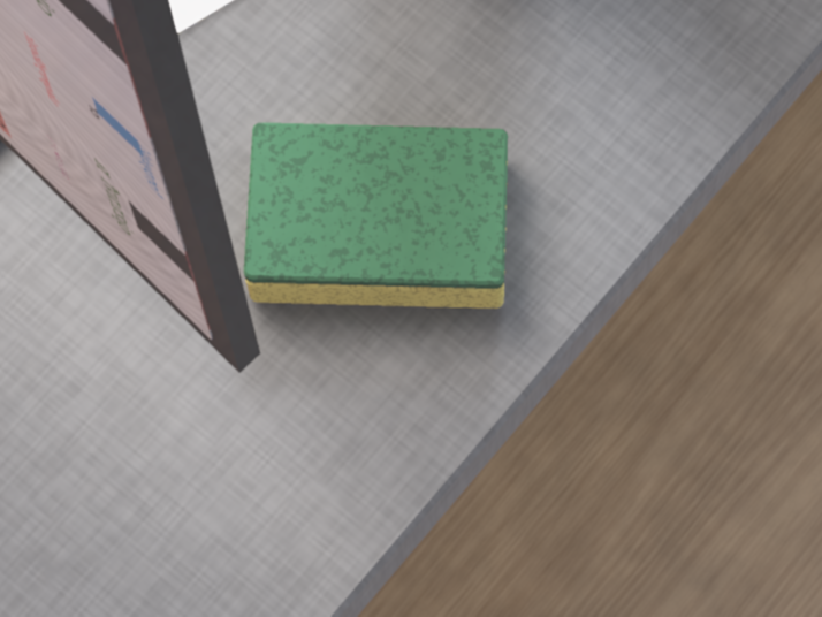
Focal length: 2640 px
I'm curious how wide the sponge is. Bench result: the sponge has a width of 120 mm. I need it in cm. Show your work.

True size = 12.0 cm (as stated)
No estimate is needed, so the answer is 12.0 cm.
